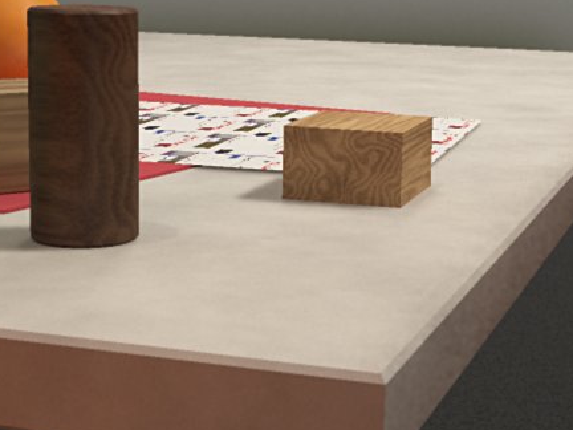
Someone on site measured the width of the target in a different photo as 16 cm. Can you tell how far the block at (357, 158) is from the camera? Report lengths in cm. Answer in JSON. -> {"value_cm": 54.2}
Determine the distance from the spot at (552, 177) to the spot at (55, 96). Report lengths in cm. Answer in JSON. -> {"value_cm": 25.7}
